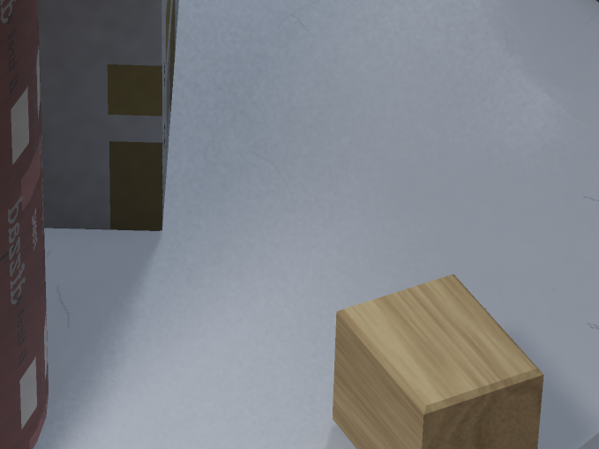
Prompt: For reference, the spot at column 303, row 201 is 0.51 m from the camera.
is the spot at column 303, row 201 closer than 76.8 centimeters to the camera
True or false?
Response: true

